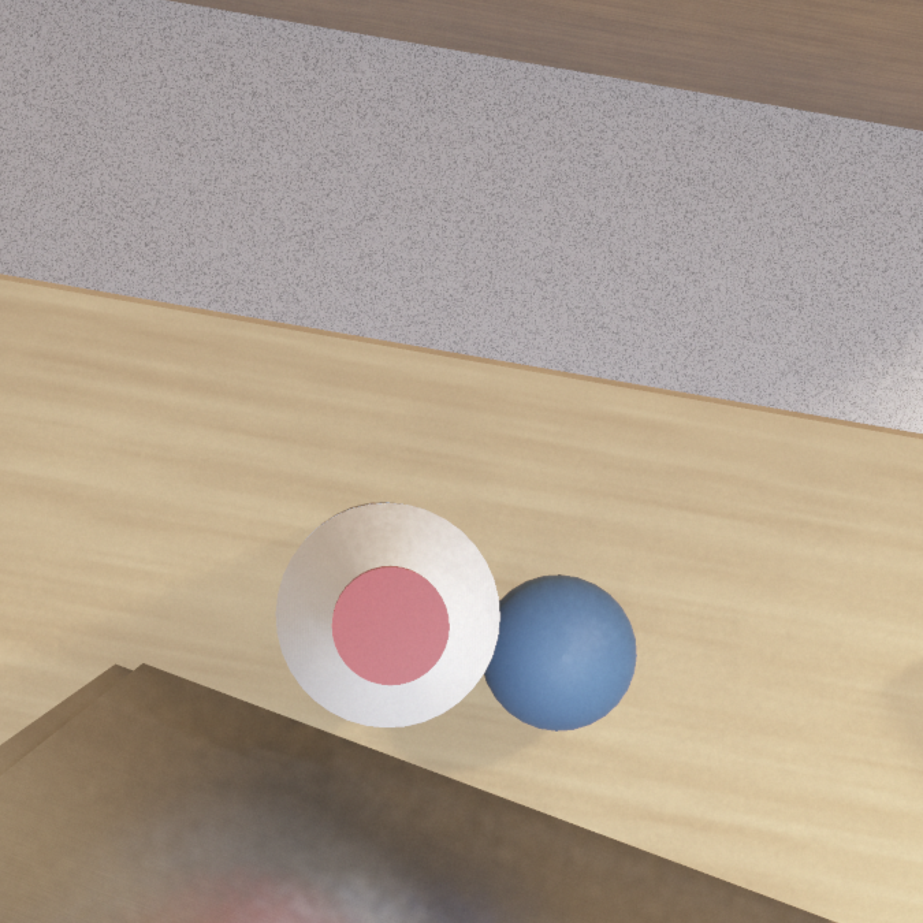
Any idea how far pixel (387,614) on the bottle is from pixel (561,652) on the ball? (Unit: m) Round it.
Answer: 0.13 m
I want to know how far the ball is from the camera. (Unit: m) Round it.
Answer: 0.65 m
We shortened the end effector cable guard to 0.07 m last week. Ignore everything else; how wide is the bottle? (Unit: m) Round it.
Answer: 0.06 m
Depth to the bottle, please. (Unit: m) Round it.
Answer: 0.54 m
